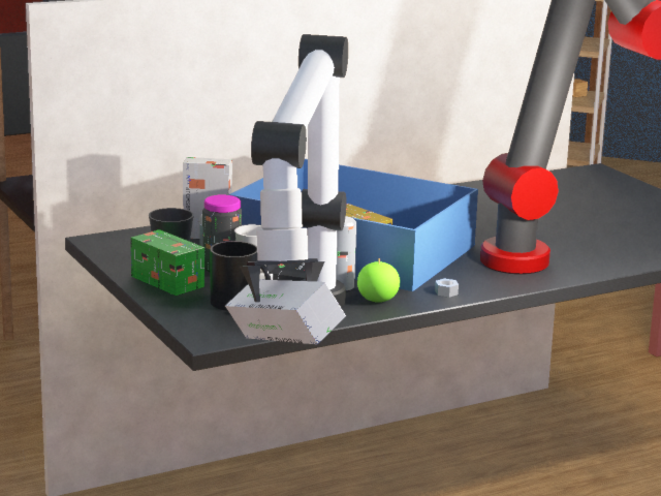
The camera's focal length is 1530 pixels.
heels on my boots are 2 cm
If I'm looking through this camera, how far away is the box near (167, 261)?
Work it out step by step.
Physical size ≈ 14.8 cm
Edge pixels: (132, 248), (204, 276)
Size in pixels = sqrt((204 - 132)^2 + (276 - 248)^2) = 77 px
Depth = focal length * physical size / size in pixels = 1530 * 14.8 / 77 = 294.1 cm
